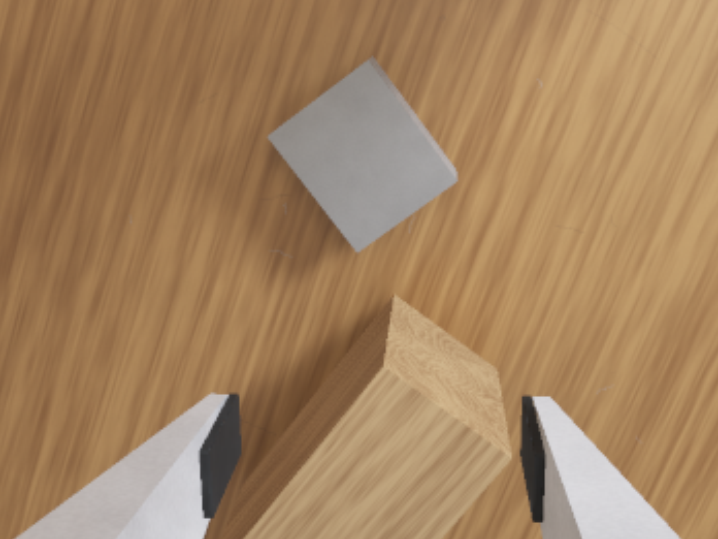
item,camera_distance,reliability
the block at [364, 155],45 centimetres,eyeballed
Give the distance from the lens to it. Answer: I'd estimate 32 centimetres.
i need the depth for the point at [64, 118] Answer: Estimated at 35 centimetres.
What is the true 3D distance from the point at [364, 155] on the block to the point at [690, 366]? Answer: I'd say 16 centimetres.
